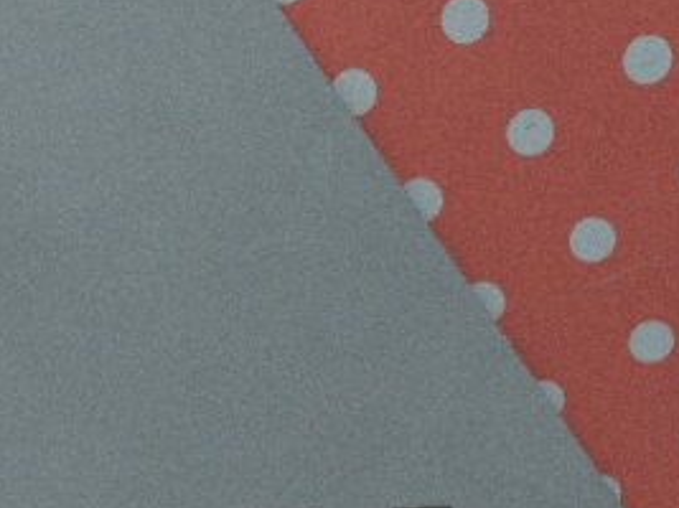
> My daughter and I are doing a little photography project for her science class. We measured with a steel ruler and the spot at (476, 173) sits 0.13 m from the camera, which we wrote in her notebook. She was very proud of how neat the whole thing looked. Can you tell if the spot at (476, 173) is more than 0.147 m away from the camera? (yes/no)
No
